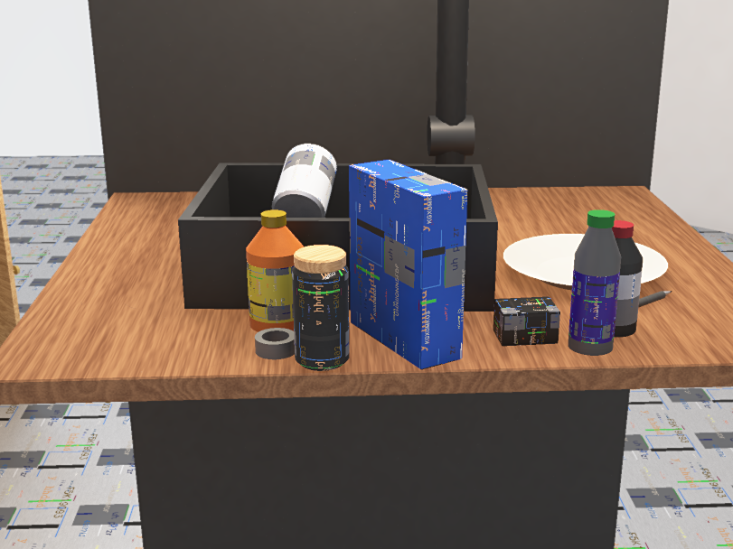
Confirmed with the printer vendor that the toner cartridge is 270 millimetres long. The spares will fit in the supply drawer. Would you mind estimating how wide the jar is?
approximately 61 millimetres
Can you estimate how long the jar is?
approximately 139 millimetres
